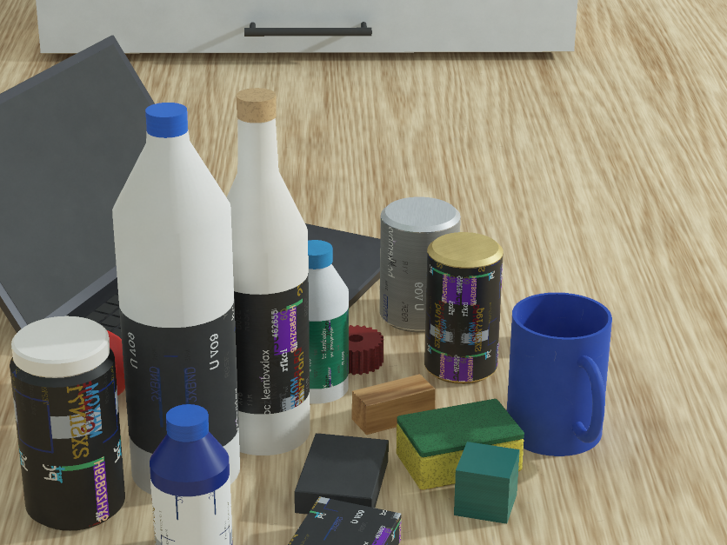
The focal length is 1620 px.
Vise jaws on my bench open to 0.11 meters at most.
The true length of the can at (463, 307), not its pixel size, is 0.13 meters.
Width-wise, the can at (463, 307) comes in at 0.06 meters.
